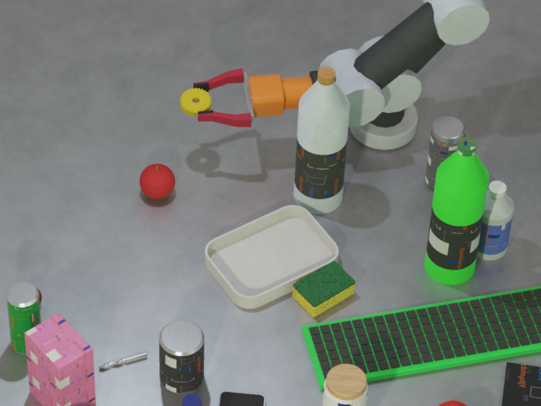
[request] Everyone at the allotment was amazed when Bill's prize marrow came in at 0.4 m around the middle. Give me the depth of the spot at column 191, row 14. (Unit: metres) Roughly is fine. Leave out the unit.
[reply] 4.2
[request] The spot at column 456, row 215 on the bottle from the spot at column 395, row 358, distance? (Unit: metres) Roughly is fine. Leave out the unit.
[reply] 0.3
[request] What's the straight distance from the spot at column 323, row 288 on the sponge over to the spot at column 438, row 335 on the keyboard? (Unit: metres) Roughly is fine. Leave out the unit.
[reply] 0.2
